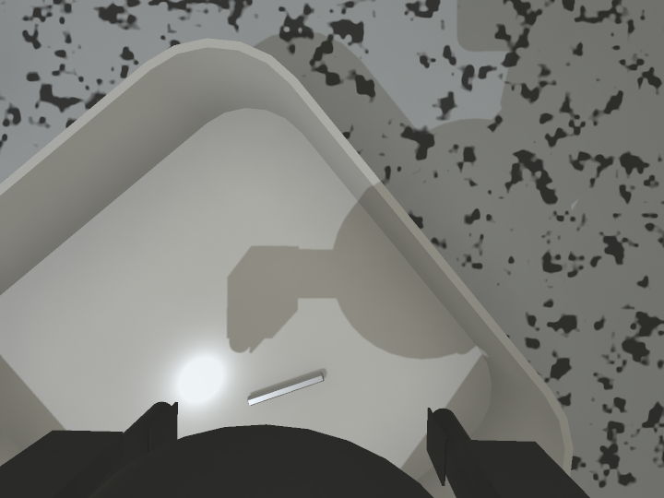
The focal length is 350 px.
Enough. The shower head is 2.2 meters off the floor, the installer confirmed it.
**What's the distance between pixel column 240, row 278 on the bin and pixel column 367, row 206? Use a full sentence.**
A straight line from pixel column 240, row 278 on the bin to pixel column 367, row 206 would be 0.068 meters long.

